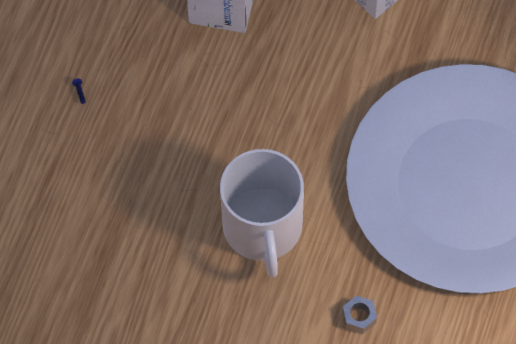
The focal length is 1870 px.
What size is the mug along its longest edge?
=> Roughly 0.12m.
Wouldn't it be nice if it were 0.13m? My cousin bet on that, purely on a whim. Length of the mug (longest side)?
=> Probably 0.12m.
